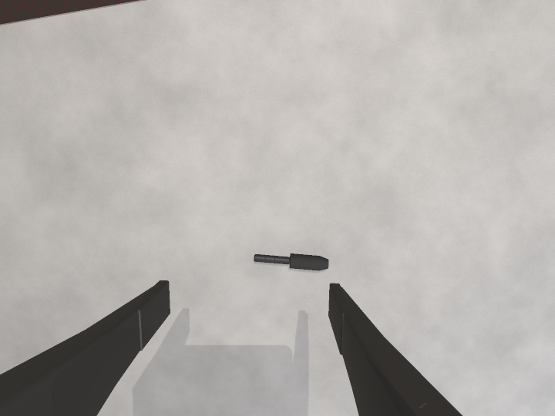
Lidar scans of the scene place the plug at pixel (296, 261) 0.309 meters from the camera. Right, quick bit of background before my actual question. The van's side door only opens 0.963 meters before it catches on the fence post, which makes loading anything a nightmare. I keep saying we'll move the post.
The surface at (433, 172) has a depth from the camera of 0.31 meters.
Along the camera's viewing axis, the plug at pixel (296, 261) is 0.309 meters out.
